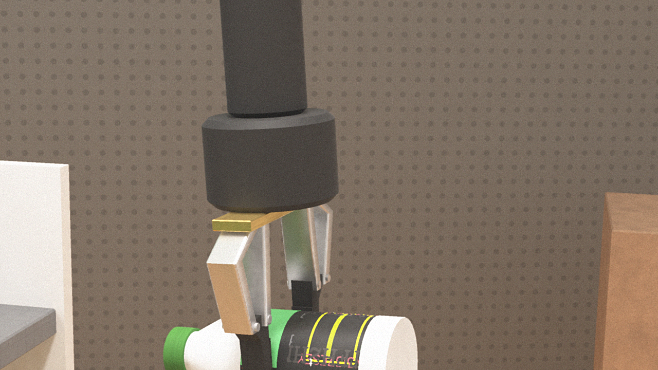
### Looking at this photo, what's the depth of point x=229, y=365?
It's about 59.1 cm away.

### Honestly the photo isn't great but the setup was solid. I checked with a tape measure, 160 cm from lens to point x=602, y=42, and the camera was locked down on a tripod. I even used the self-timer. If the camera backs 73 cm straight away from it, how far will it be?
It works out to 233 cm.

